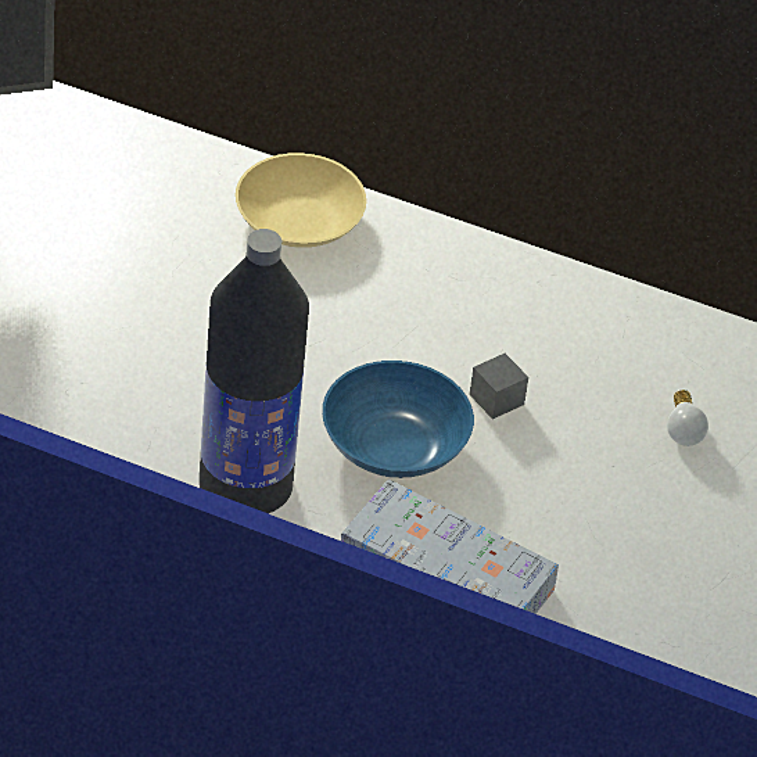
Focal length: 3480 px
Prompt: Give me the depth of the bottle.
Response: 3.08 m

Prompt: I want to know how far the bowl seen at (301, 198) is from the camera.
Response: 3.51 m

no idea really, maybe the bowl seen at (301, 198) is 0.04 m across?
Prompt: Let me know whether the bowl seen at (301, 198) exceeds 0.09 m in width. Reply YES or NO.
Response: YES

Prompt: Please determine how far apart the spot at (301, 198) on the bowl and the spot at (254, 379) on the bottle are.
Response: 0.47 m

